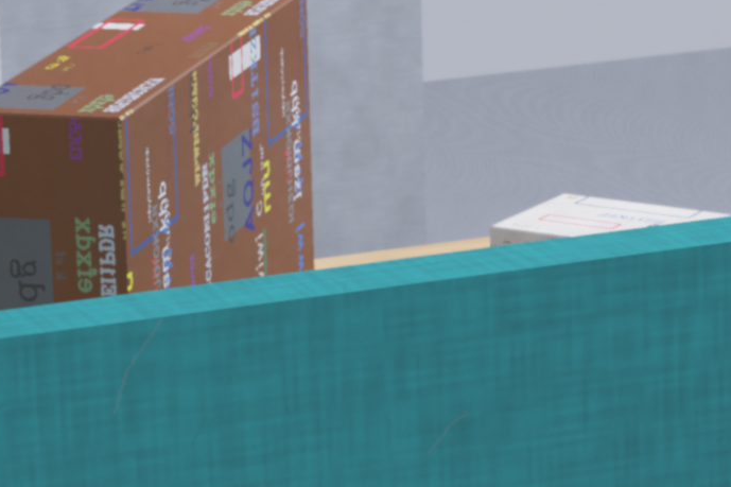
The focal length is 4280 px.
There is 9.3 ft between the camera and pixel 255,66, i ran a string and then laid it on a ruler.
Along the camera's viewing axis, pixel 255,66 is 9.3 ft out.
